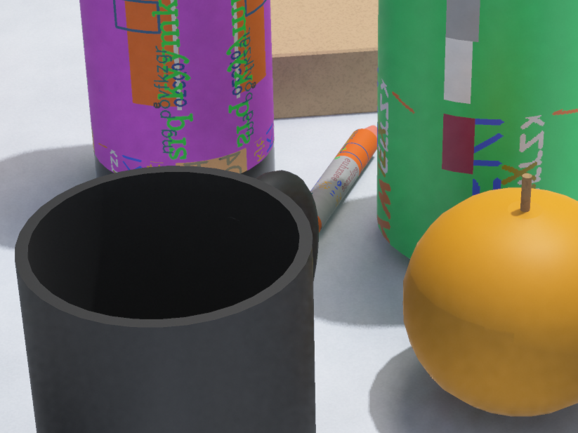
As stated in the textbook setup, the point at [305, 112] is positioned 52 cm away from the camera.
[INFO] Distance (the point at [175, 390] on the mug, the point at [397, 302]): 12.5 cm
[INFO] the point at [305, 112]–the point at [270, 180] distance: 14.8 cm
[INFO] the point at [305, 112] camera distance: 52 cm
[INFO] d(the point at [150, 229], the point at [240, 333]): 5.5 cm
